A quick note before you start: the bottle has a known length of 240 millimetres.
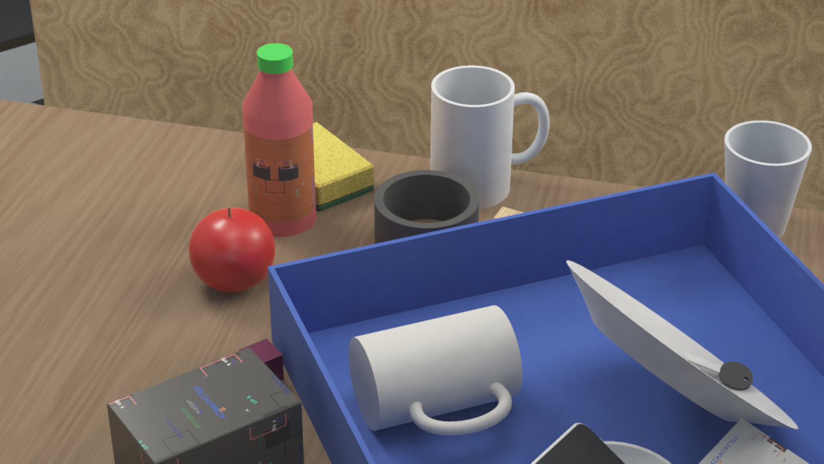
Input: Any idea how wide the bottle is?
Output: 81 millimetres.
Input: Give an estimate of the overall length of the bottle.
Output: 240 millimetres.
